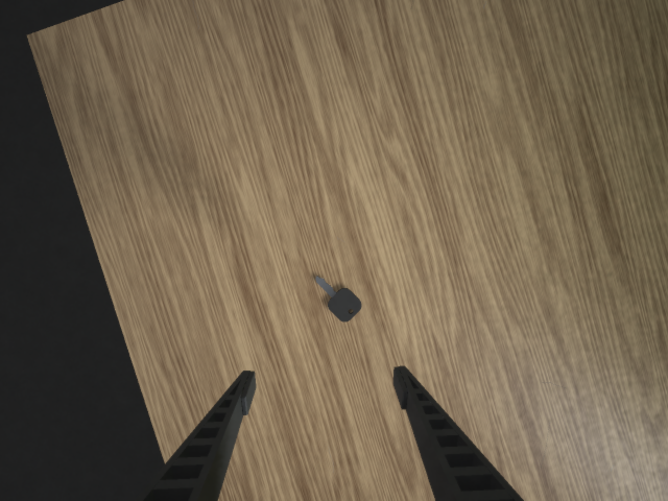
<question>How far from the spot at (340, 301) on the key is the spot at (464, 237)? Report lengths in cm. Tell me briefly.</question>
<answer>About 10.8 cm apart.</answer>
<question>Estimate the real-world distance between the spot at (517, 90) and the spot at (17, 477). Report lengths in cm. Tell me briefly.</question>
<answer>Approximately 215.1 cm.</answer>
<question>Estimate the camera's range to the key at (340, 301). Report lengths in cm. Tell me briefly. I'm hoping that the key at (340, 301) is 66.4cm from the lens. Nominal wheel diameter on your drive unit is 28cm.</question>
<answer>Somewhere near 21.3 cm.</answer>
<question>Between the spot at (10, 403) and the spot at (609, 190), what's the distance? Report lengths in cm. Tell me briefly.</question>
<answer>About 202.6 cm.</answer>
